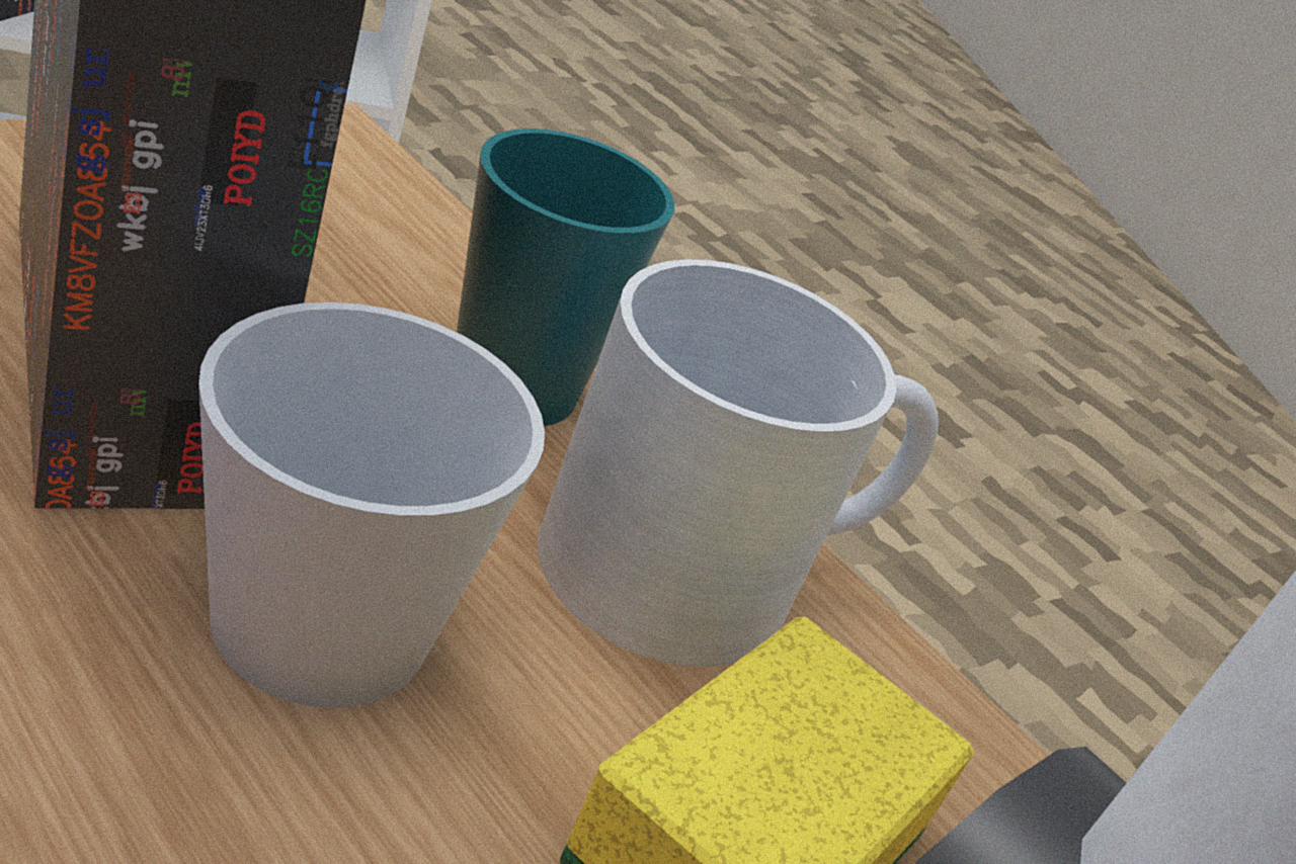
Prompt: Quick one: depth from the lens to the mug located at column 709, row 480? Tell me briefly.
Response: It's 39.3 centimetres away.

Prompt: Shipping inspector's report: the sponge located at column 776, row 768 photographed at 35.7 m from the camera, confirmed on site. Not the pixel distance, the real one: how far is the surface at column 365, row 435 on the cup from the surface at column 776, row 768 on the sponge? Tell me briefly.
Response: Straight line: 14.4 centimetres.

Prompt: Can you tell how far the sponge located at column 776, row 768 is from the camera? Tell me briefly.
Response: 35.7 m can't be right. It looks like about 35.7 centimetres.

